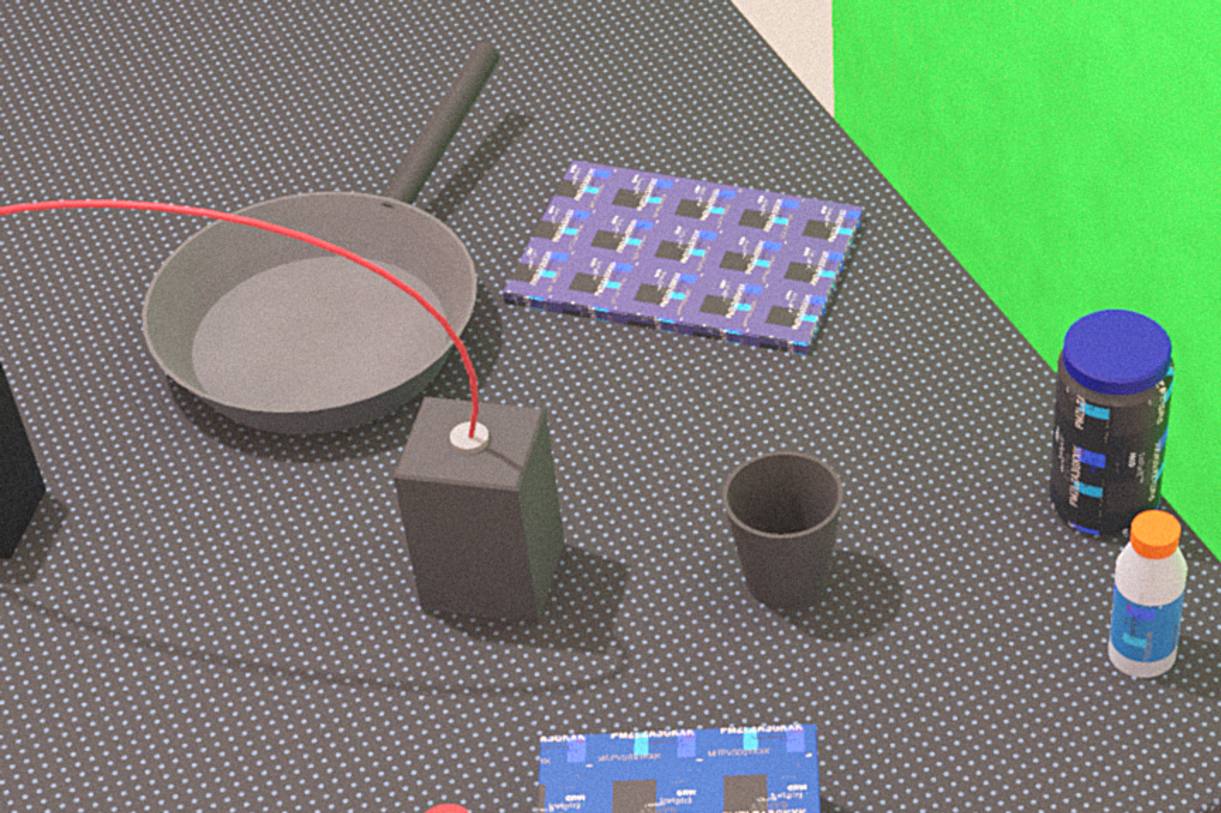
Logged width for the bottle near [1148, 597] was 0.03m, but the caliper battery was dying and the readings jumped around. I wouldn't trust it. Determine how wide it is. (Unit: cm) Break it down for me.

Depth ~ 161.4 cm
Edge pixels: (1113, 590), (1182, 598)
Span in pixels = sqrt((1182 - 1113)**2 + (598 - 590)**2) = 69 px
Focal length ~ 2540 px
Real span = depth * span in pixels / focal length = 161.4 * 69 / 2540 = 4.4 cm
